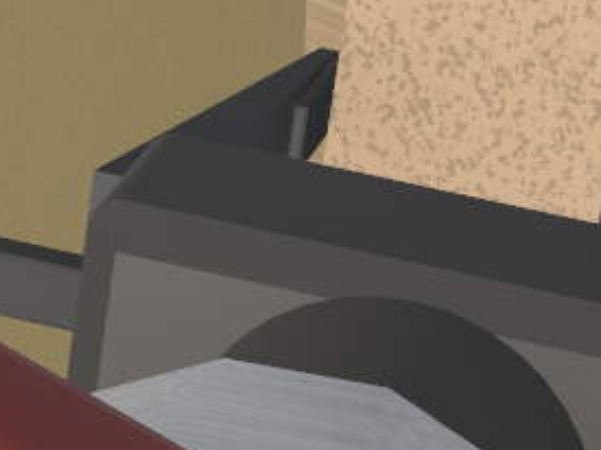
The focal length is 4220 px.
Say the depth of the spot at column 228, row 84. The camera is 1.745 meters from the spot at column 228, row 84.
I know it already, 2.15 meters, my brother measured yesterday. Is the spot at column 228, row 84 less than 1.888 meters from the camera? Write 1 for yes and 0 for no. 0
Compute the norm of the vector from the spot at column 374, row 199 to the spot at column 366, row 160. I get 0.14 meters.
